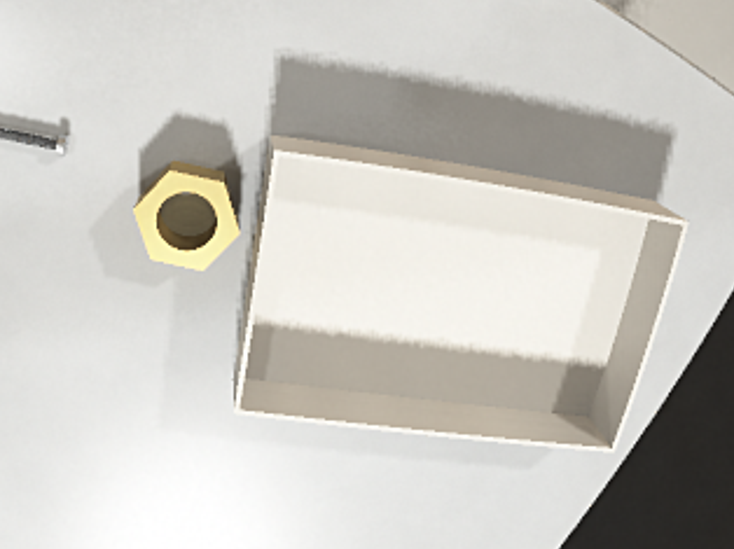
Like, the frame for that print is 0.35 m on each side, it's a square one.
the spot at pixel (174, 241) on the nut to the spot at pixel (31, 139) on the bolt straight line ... 0.074 m
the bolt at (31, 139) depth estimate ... 0.324 m
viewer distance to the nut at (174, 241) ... 0.342 m
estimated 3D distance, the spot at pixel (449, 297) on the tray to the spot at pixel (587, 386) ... 0.09 m
